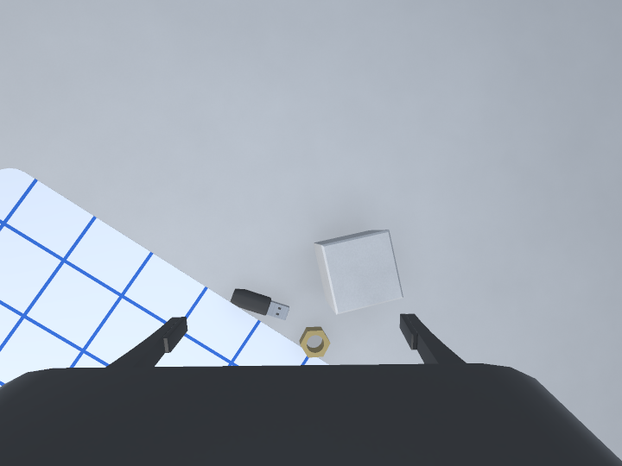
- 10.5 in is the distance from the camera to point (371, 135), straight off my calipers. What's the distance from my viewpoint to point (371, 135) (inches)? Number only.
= 10.5
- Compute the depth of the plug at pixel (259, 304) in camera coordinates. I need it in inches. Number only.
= 9.6
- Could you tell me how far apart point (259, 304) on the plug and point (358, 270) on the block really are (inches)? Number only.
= 3.2
